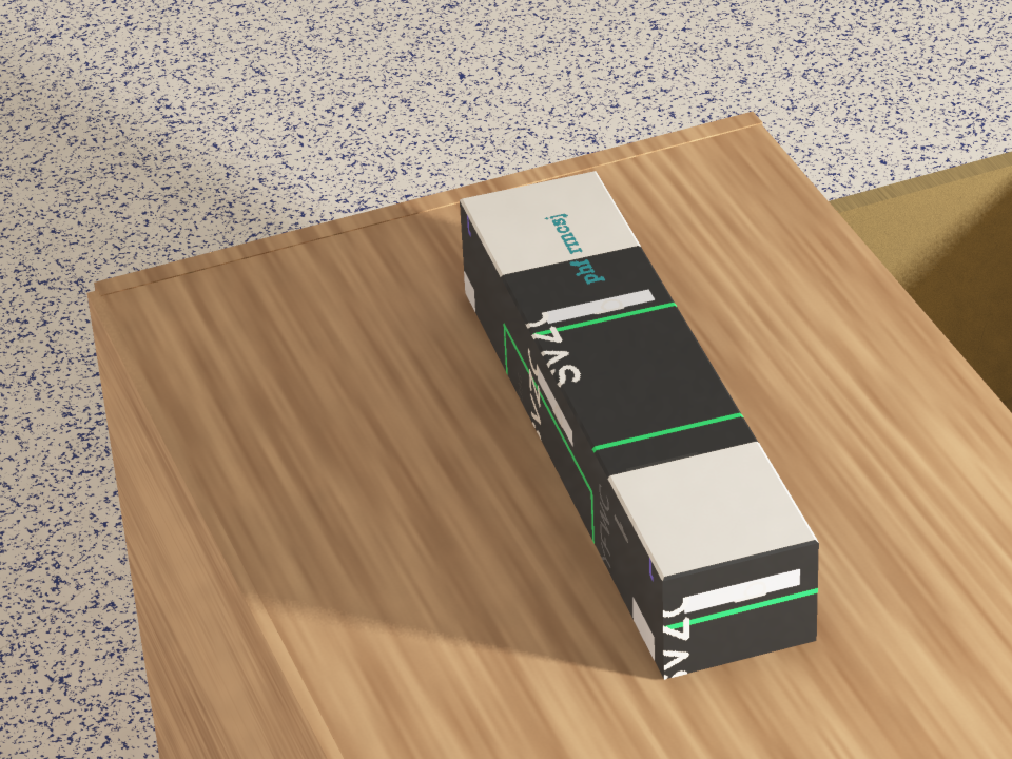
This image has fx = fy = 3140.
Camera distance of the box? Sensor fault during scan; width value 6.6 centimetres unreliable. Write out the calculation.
True size ~ 5.7 cm
Opposite edges: (554, 463), (719, 378)
Apparent size = sqrt((719 - 554)**2 + (463 - 378)**2) = 186 px
Depth = focal length * true size / apparent size = 3140 * 5.7 / 186 = 96.2 cm
